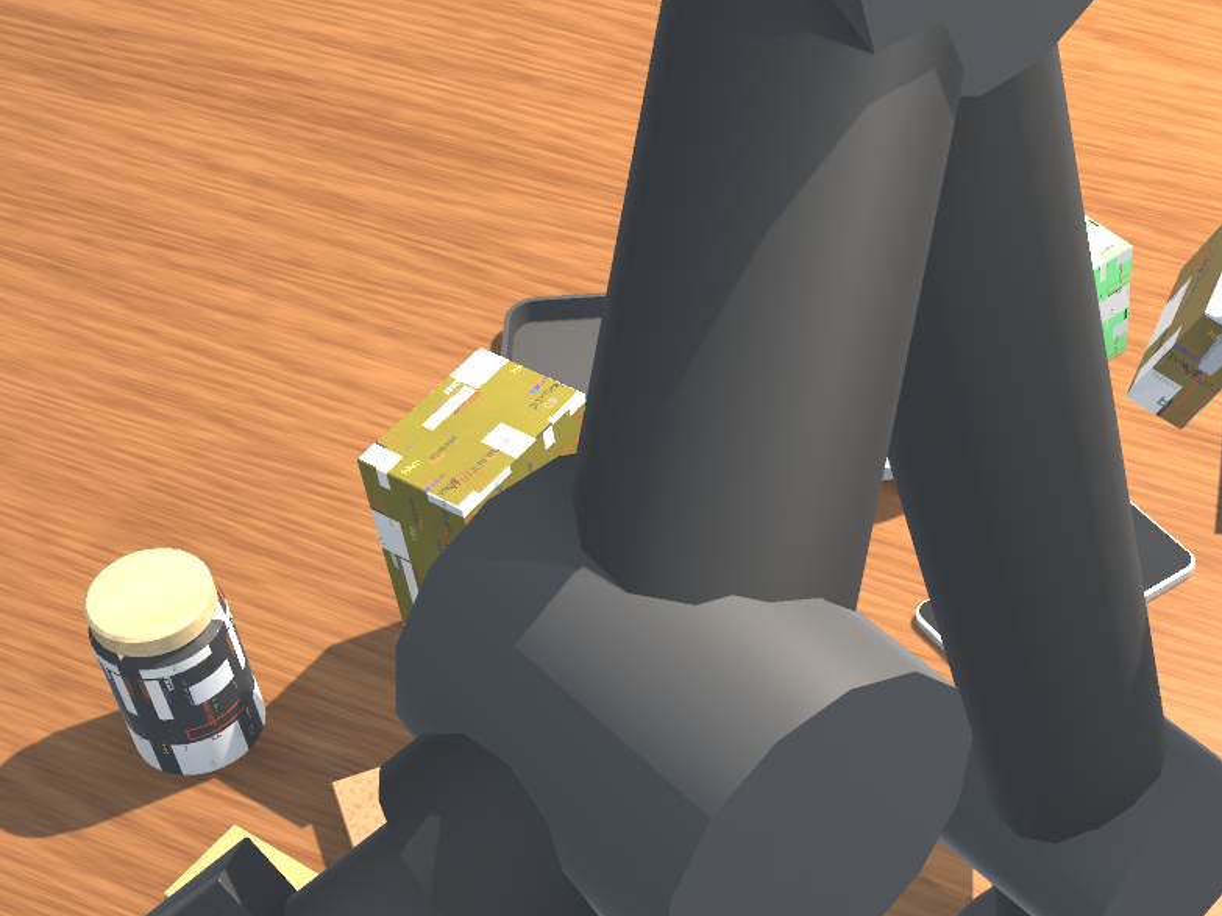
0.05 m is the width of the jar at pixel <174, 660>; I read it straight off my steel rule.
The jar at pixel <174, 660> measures 0.05 m across.
